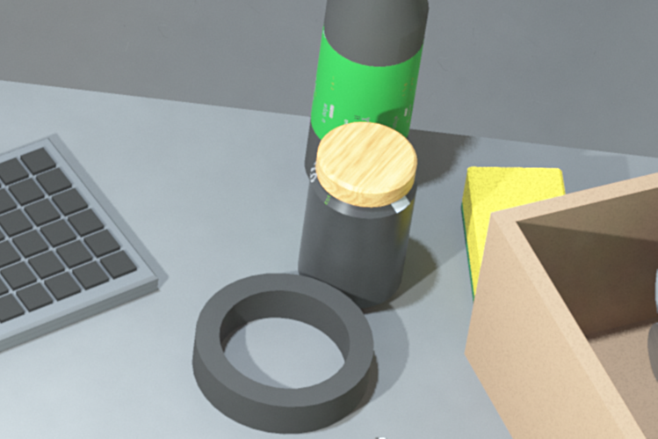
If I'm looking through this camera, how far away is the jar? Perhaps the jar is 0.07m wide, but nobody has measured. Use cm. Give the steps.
True span: about 6.2 cm
Edge pixels: (305, 205), (410, 223)
Span in pixels = sqrt((410 - 305)^2 + (223 - 205)^2) = 107 px
Focal length: about 4210 px
Distance from the camera = focal length * true span / span in pixels = 4210 * 6.2 / 107 = 243.9 cm
